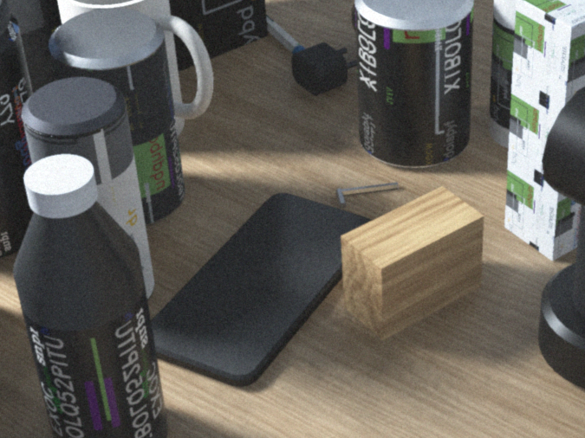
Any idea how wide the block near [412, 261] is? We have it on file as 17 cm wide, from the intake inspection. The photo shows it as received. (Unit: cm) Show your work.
Actual size = 17.0 cm (your figure)
There's nothing to calculate: the width is 17.0 cm.
